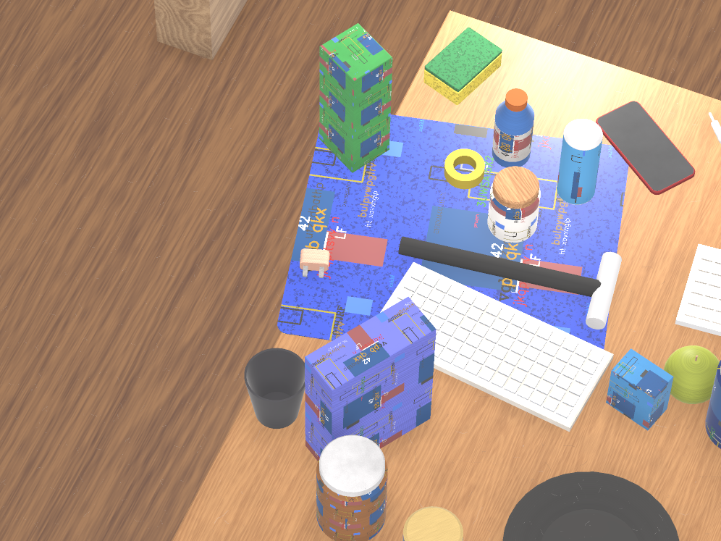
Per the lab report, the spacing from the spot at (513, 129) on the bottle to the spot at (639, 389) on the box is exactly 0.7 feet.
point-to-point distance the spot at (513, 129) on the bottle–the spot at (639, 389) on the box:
0.7 feet
